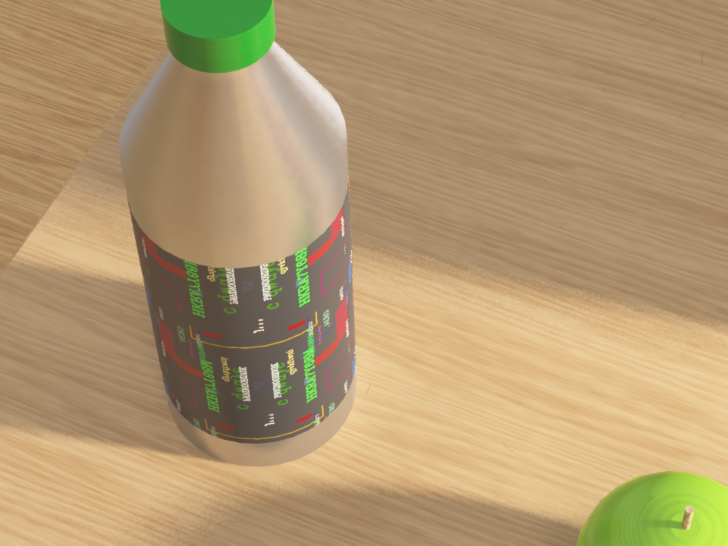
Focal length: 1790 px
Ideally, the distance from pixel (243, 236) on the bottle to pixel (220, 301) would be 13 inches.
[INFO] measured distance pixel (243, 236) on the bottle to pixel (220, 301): 1.3 inches
